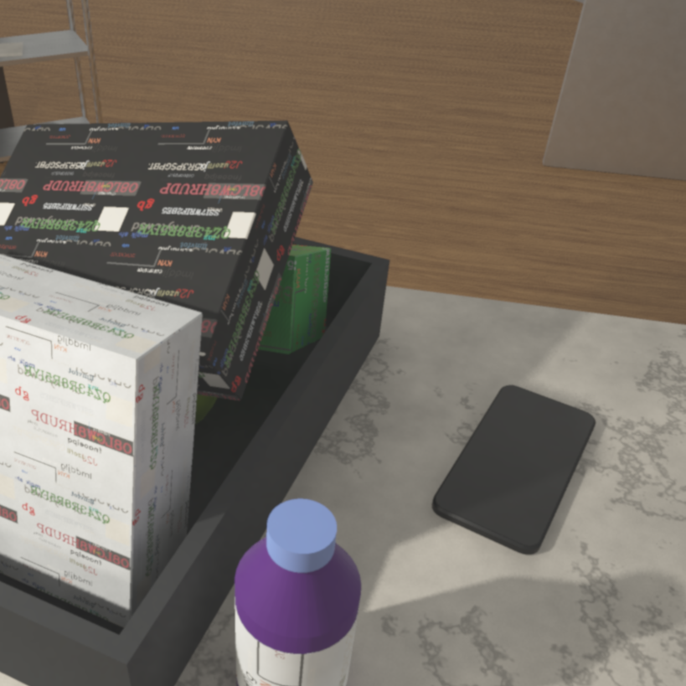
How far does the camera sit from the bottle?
33.8 cm
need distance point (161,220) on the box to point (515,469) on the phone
28.9 cm
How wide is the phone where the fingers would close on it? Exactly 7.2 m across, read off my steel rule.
7.2 m can't be right. It looks like about 7.2 cm.
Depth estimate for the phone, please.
53.3 cm
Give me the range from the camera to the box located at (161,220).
47.8 cm
